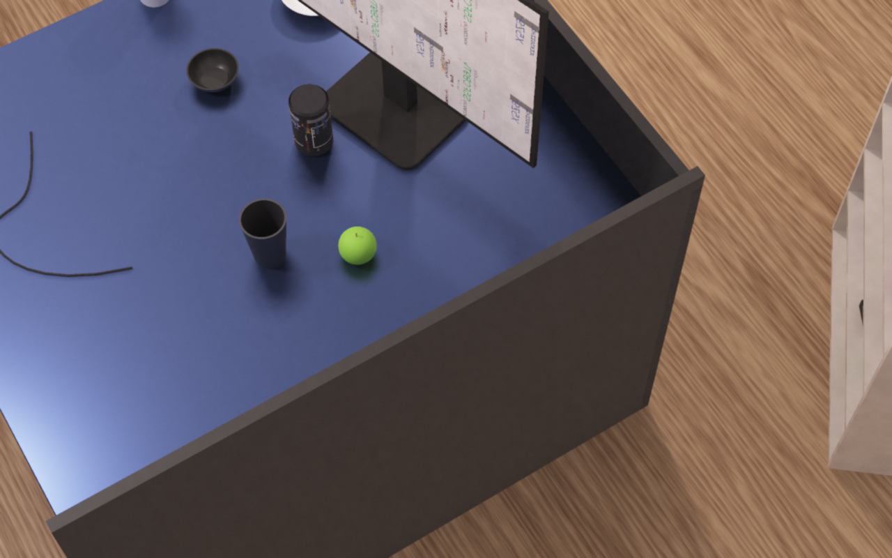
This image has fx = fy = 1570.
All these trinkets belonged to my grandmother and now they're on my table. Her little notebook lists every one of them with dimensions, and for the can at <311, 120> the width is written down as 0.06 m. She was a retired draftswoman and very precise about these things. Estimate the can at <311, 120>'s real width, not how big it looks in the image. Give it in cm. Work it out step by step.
Actual size ≈ 6.0 cm (given)
There's nothing to calculate: the width is 6.0 cm.
